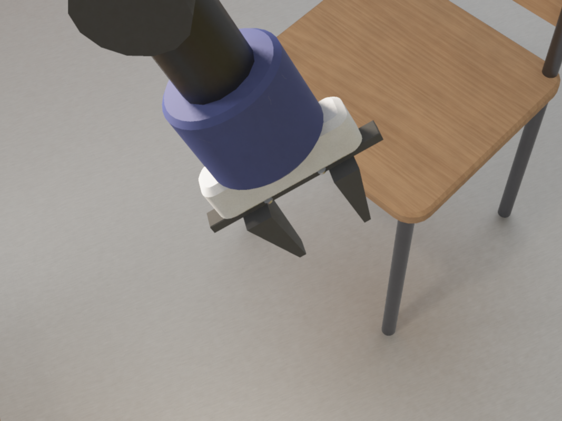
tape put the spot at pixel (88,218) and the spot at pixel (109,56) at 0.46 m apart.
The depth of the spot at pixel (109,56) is 2.294 m.
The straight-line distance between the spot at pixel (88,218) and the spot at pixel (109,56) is 0.46 m.
